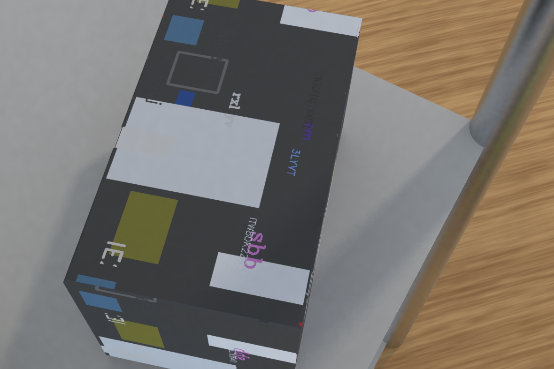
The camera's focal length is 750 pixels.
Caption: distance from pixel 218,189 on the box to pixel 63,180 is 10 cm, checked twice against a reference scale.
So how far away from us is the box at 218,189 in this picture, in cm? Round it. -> Roughly 21 cm
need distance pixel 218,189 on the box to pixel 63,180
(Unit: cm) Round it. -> 10 cm
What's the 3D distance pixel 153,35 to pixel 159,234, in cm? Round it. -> Roughly 14 cm
